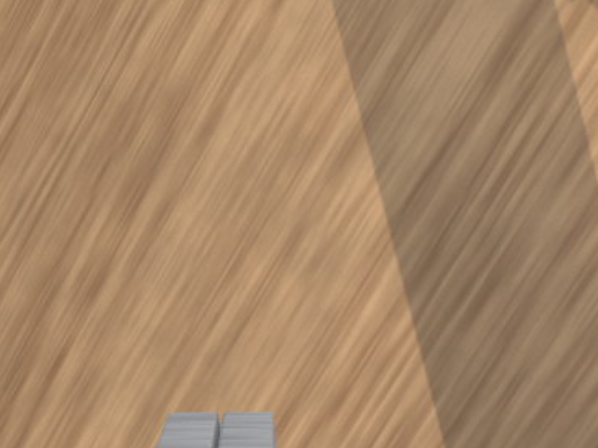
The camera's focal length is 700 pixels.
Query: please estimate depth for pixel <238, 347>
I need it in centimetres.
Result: About 34 centimetres from the camera.
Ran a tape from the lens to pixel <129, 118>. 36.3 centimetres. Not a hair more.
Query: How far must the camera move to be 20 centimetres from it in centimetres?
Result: That would be 16.3 centimetres.
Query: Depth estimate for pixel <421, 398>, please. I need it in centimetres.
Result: Depth: 31 centimetres.
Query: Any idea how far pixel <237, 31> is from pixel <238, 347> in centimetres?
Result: 15.4 centimetres
